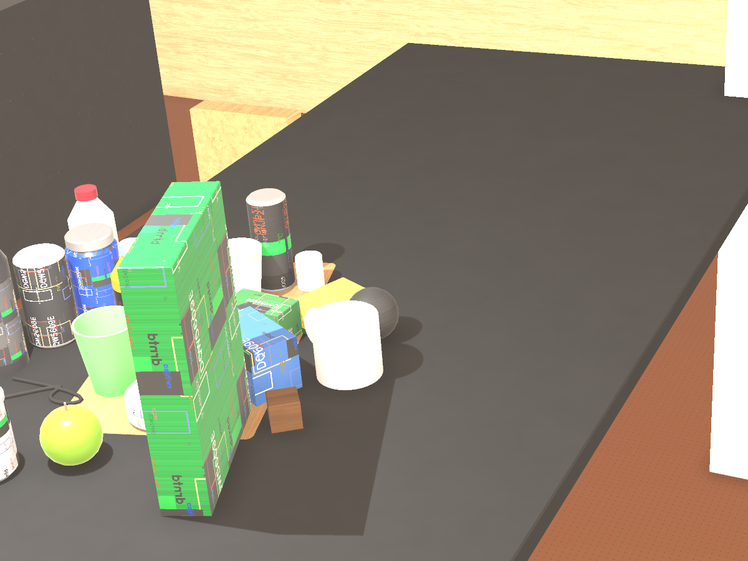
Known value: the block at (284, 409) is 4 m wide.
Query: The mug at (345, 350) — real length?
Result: 11 cm
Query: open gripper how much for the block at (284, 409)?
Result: It looks closer to 4 cm, so I'd double-check that 4 m.
